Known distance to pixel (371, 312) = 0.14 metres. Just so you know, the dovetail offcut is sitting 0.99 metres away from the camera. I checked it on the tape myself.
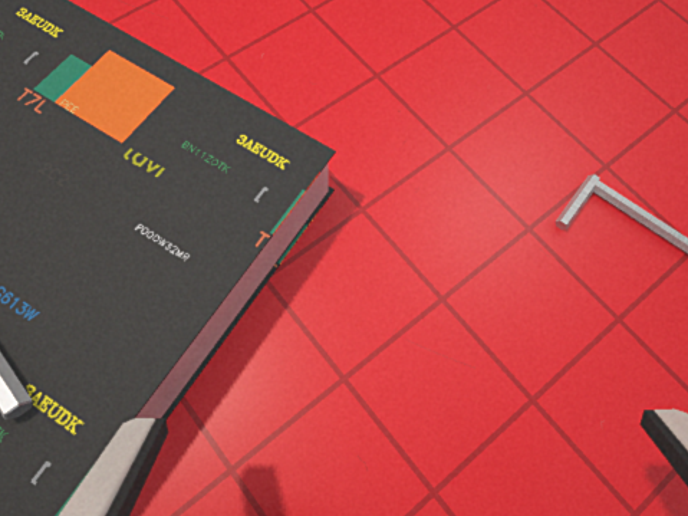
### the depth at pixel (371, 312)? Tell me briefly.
Pixel (371, 312) sits 0.14 metres from the camera.

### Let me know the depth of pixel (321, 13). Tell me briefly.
Measured from the camera, pixel (321, 13) is 0.181 metres away.

